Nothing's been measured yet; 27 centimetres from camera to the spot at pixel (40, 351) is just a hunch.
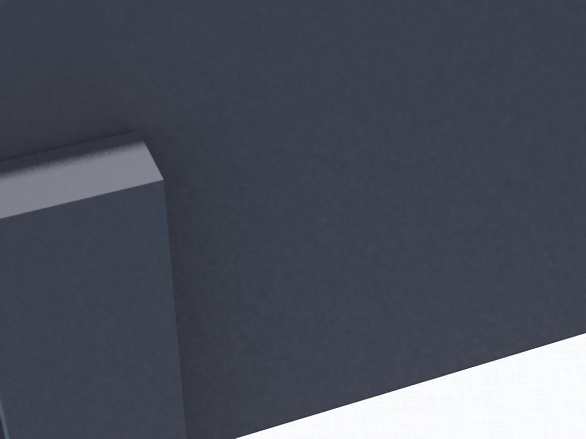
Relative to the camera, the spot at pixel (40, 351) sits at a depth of 37.7 centimetres.
